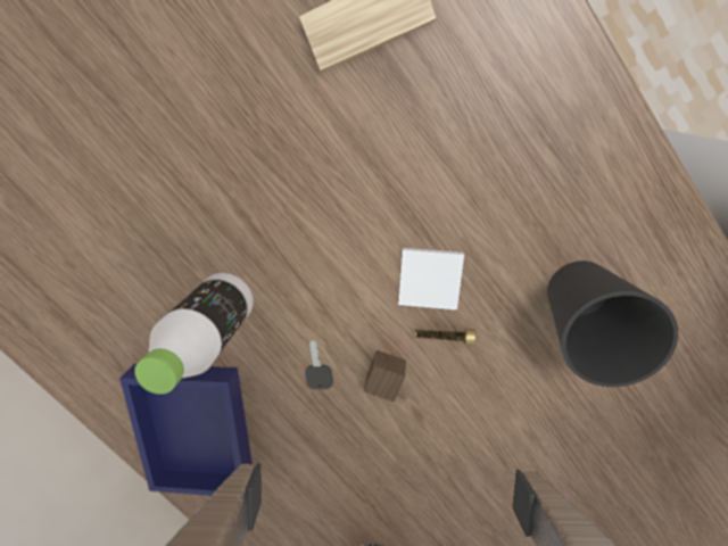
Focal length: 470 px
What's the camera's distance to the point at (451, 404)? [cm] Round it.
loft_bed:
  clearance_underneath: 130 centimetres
47 centimetres.
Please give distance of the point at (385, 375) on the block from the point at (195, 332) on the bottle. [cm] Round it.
17 centimetres.
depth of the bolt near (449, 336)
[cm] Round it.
43 centimetres.
